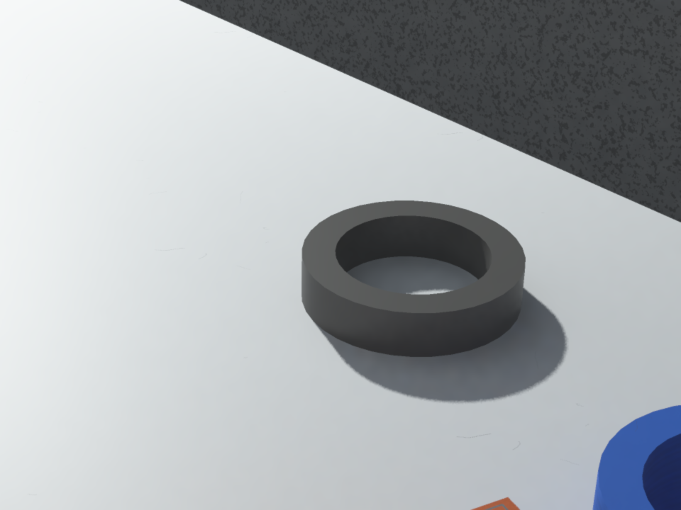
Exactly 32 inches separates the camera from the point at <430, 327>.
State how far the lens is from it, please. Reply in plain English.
Using the given value, 32 inches.
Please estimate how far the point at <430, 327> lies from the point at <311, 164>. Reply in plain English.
Straight line: 9.5 inches.
